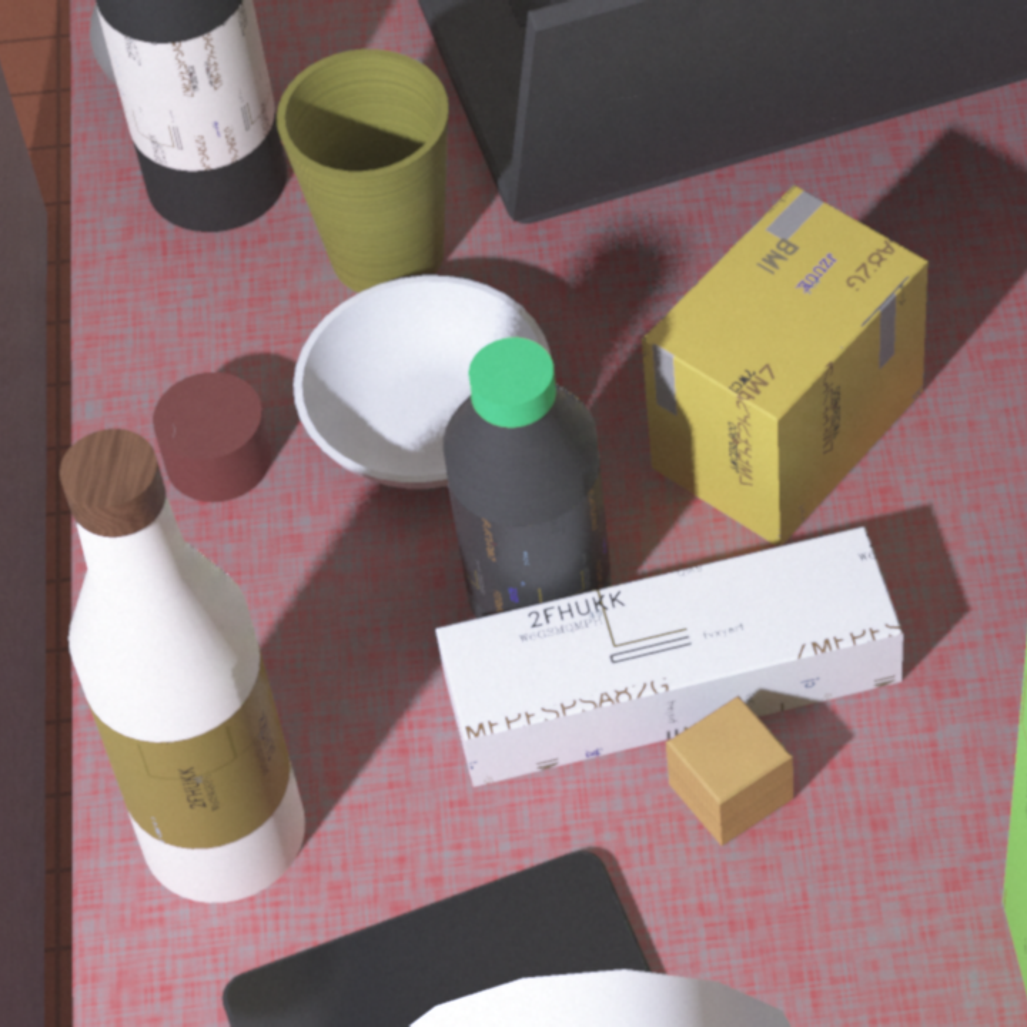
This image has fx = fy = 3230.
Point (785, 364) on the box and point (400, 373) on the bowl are 0.19 m apart.
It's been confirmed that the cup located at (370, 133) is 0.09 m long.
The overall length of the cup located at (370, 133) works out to 0.09 m.
